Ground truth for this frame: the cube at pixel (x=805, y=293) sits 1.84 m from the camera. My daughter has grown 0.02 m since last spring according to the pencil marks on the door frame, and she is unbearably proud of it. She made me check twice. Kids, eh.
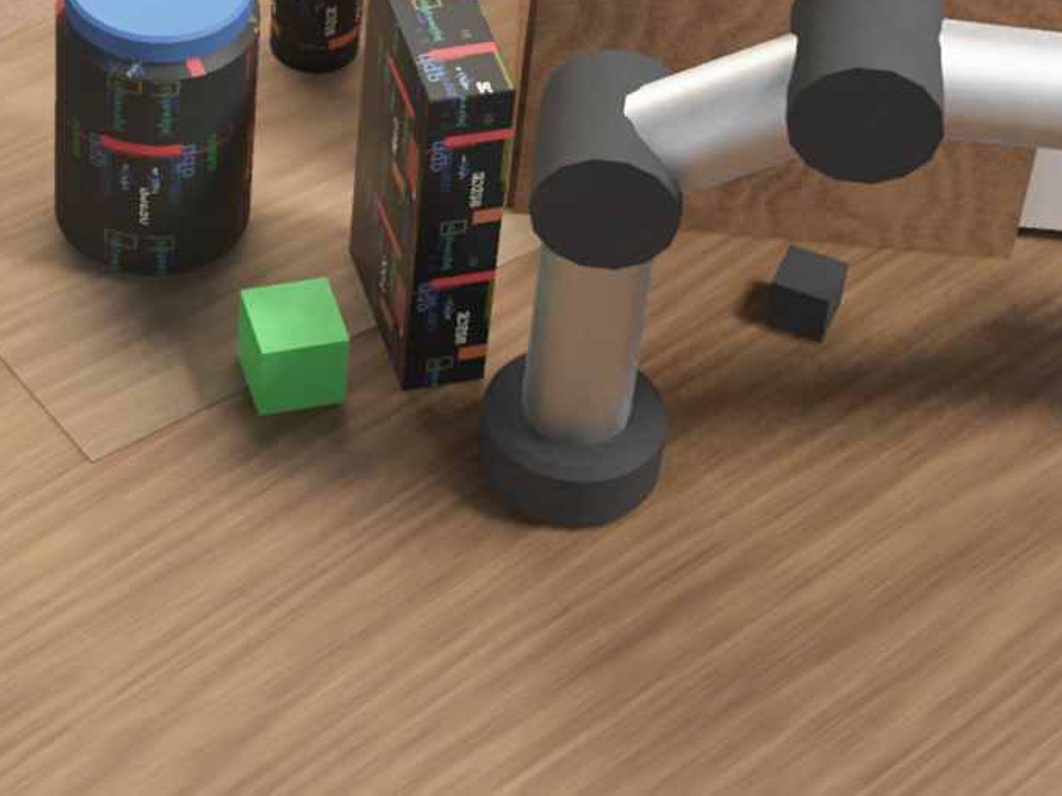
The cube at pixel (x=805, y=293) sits 1.84 m from the camera.
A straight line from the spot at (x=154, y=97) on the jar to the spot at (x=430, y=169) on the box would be 0.14 m long.
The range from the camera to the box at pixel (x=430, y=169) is 1.72 m.
